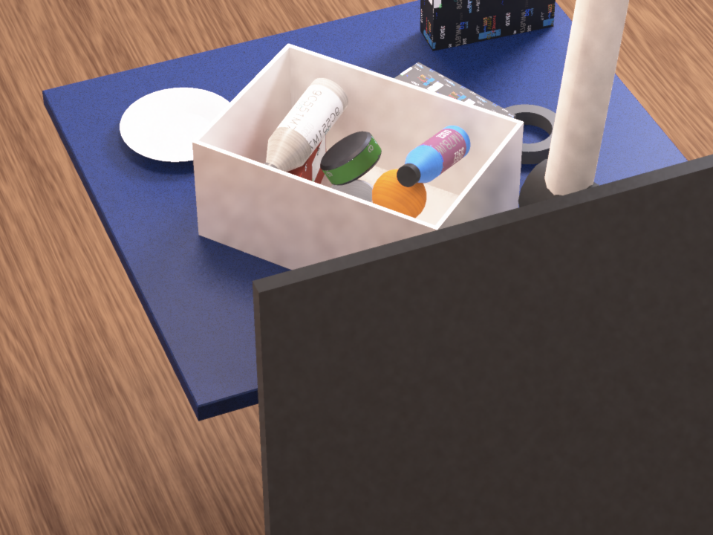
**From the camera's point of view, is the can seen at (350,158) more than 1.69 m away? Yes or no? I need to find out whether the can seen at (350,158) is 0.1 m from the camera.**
Yes.

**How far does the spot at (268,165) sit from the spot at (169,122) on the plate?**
0.34 m.

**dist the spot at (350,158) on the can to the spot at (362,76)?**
0.17 m.

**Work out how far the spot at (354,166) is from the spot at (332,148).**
0.07 m.

